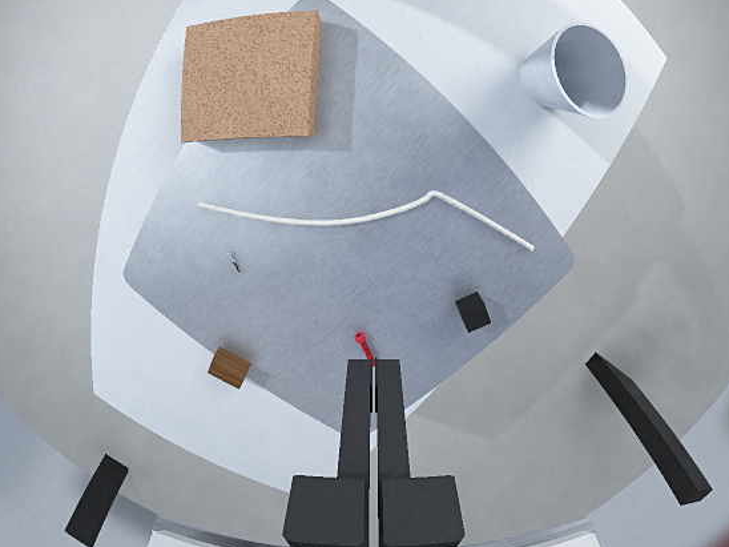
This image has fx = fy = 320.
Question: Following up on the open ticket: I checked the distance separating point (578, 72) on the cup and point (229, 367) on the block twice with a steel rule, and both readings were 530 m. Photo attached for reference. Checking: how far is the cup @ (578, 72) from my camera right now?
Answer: 234 millimeters.

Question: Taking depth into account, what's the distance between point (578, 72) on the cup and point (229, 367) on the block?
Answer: Roughly 529 millimeters. The 530 m figure must have the wrong number or unit.

